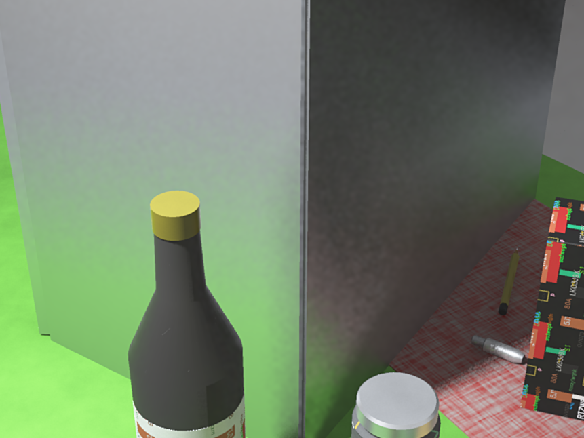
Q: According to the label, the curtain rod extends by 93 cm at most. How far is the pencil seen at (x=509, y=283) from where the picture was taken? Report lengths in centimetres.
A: 103 centimetres, roughly.
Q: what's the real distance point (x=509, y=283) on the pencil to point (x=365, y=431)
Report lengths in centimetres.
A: roughly 37.8 centimetres
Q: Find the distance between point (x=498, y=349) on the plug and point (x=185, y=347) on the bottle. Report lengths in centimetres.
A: Roughly 40.2 centimetres.
